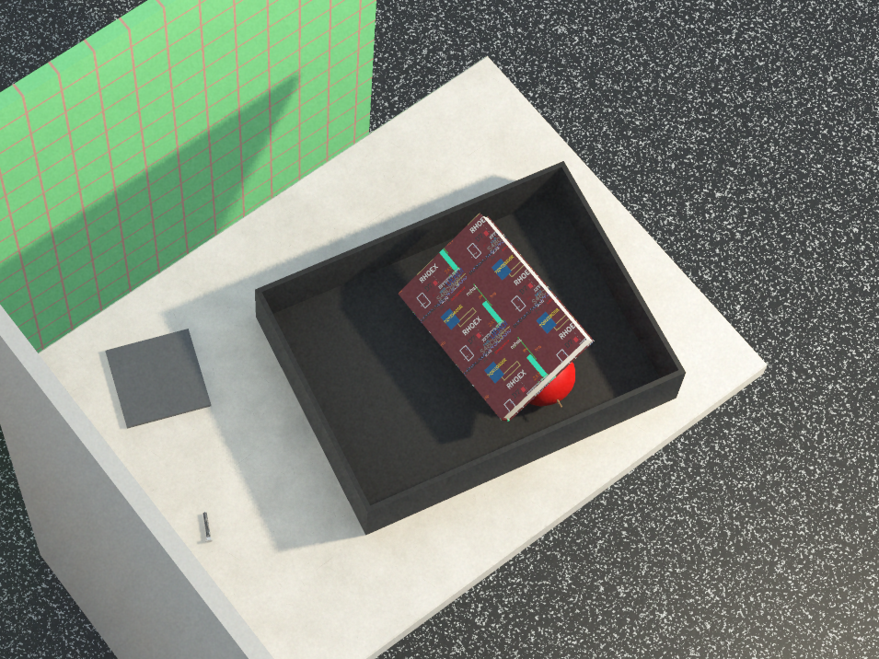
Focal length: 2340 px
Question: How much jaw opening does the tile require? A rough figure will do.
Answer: Around 0.1m, I'd say.

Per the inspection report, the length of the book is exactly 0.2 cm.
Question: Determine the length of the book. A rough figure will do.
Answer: About 0.2m, going by the photo. Is 0.2 cm a typo?

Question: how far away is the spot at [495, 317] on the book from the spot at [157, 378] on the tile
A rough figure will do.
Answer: Somewhere around 0.4m.

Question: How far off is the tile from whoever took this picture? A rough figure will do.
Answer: Somewhere near 2.7m.

